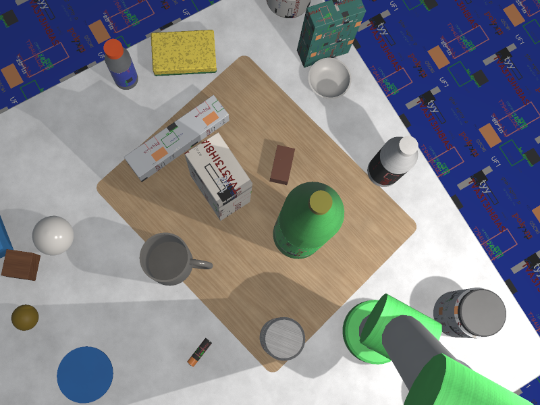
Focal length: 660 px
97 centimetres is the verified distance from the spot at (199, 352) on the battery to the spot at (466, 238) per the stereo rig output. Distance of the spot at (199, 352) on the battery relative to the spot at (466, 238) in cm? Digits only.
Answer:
97
